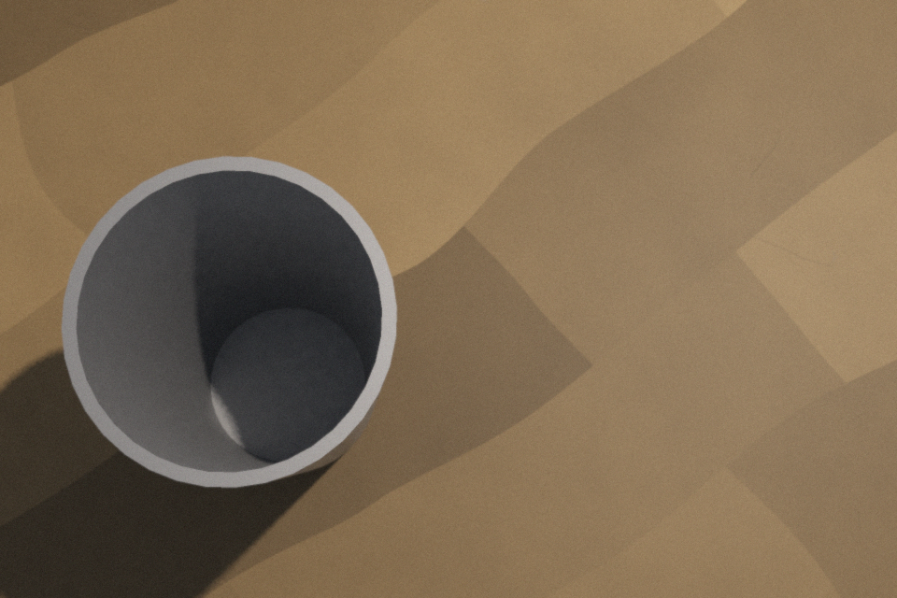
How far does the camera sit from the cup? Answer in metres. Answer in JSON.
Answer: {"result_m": 0.421}
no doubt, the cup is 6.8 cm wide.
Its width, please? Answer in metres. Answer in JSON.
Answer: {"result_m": 0.068}
